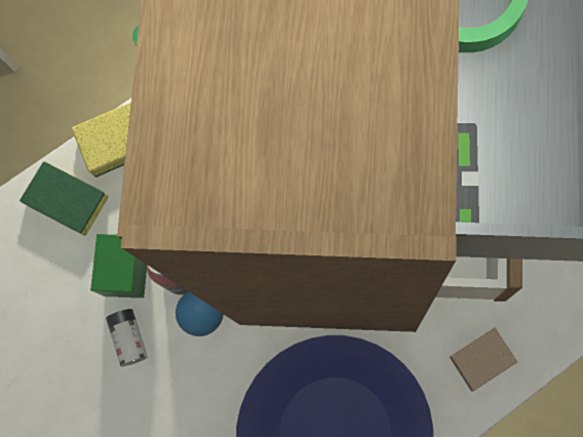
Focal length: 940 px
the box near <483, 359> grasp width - 6.2 cm
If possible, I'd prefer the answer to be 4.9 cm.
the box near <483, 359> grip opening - 6.2 cm
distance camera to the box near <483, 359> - 109.3 cm
